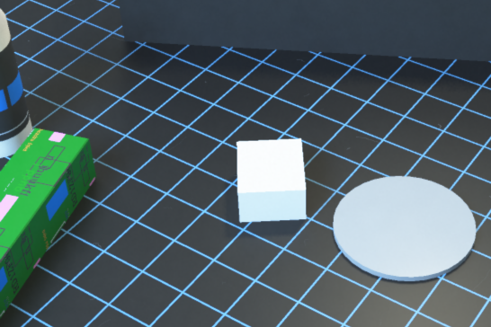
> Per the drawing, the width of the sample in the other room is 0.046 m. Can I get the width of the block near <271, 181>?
Around 0.045 m across.
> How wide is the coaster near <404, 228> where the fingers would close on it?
I'd say 0.095 m.
